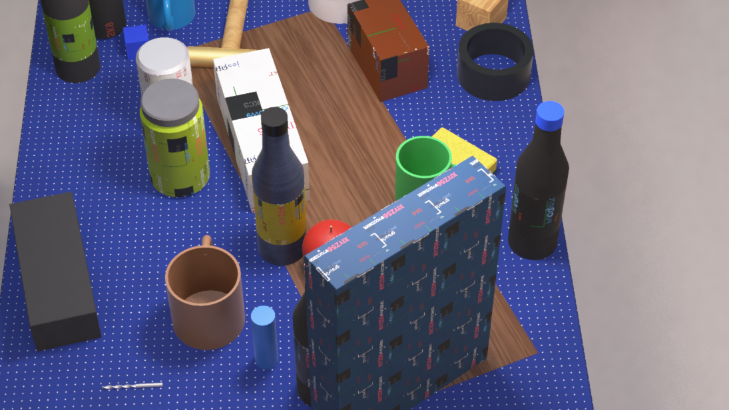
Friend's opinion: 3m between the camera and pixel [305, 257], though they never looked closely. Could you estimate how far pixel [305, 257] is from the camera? About 1.47m.
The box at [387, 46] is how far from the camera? I'd say 1.97m.
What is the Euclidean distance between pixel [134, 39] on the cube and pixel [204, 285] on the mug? Somewhere around 0.41m.
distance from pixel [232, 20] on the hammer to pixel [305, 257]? Somewhere around 0.69m.
